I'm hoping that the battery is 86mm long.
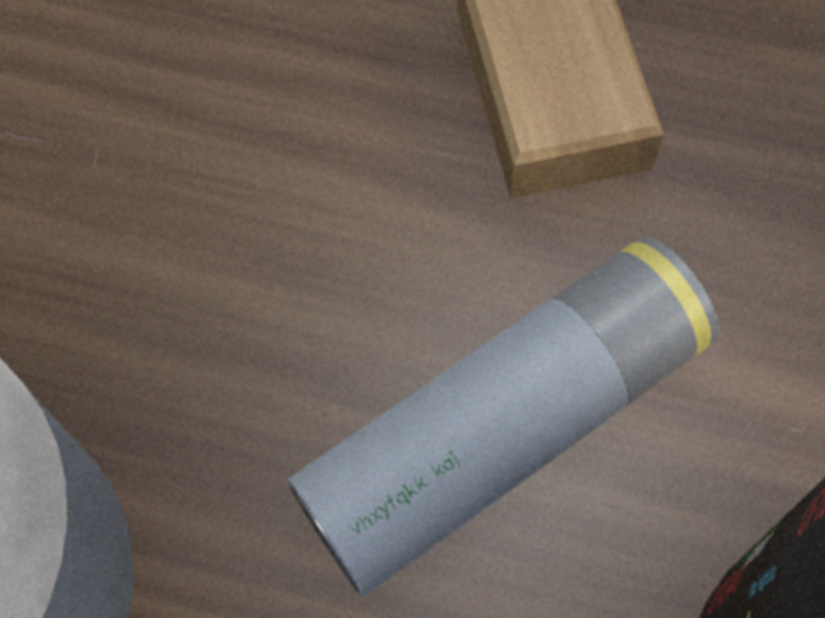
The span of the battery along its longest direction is 70mm.
